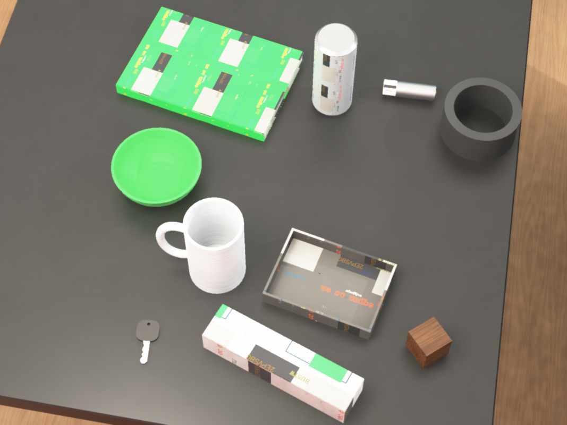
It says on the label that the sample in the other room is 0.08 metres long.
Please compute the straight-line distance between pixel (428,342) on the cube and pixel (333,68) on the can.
The direct distance between pixel (428,342) on the cube and pixel (333,68) on the can works out to 0.36 metres.
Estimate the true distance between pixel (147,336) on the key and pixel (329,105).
The straight-line distance between pixel (147,336) on the key and pixel (329,105) is 0.39 metres.
